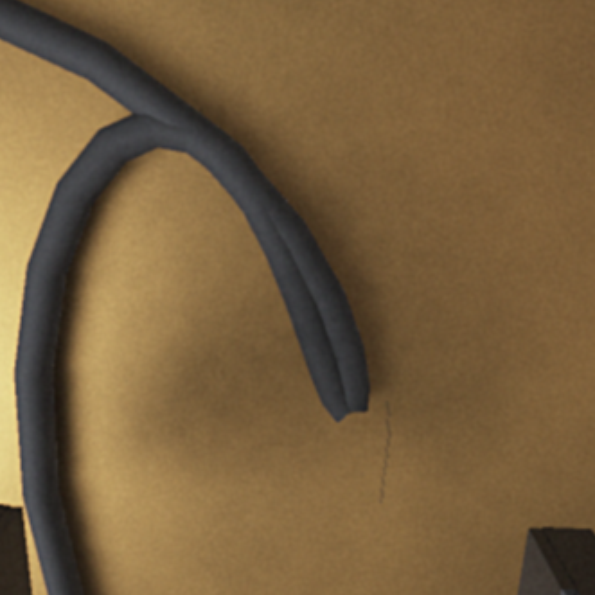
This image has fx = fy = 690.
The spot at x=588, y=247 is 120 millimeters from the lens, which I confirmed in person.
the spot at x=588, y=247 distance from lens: 120 millimeters
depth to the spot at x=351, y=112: 114 millimeters
